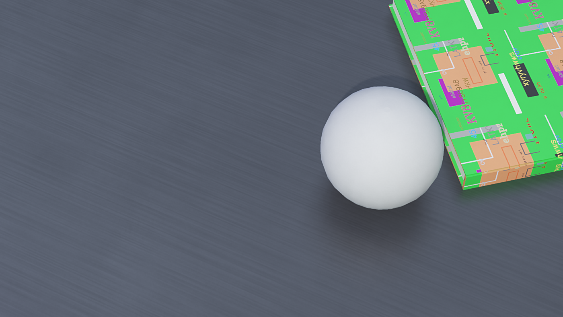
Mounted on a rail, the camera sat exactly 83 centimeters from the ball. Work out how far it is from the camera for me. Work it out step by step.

Depth ≈ 83.0 cm, as given
So the depth is 83.0 cm.
